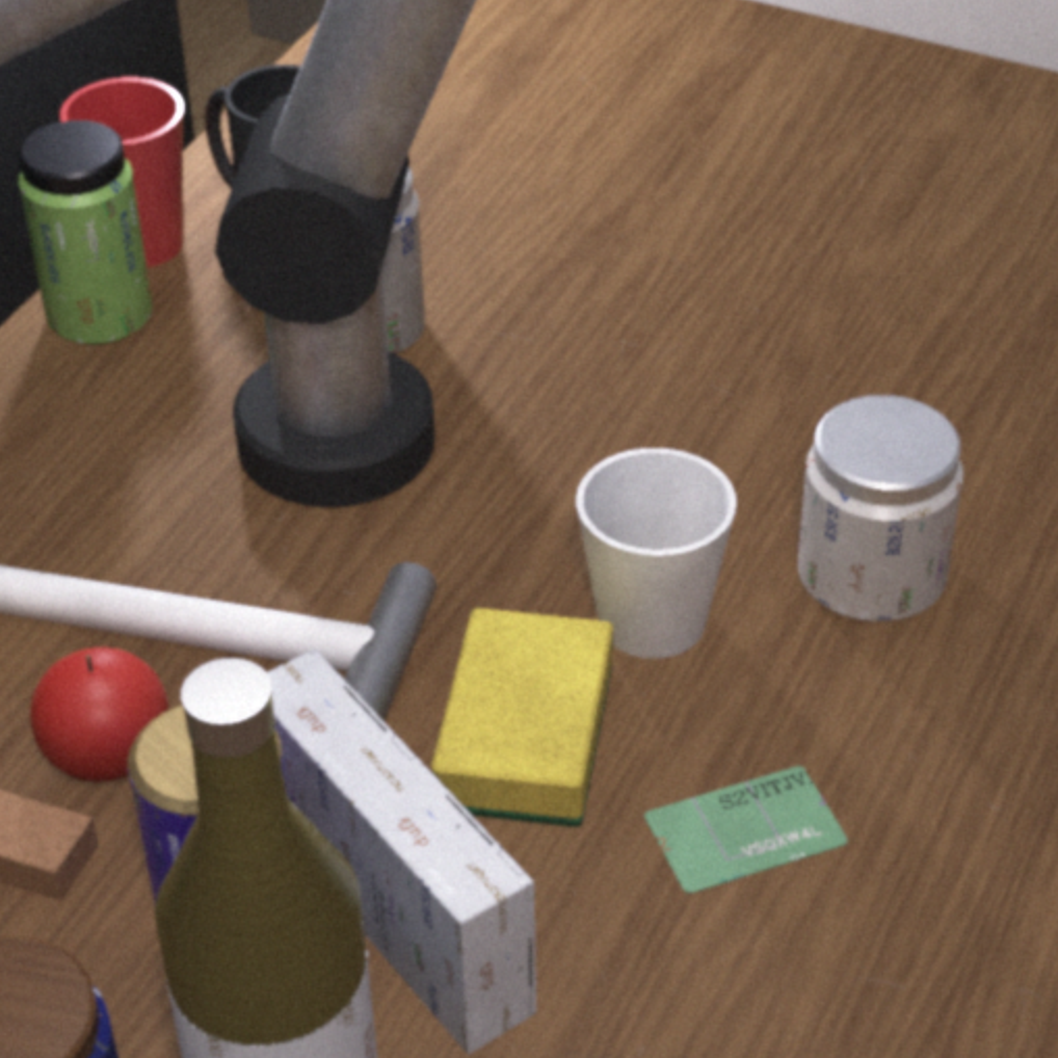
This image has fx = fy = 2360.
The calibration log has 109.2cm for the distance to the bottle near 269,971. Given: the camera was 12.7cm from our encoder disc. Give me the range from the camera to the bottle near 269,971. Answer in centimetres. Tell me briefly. 109.2cm.
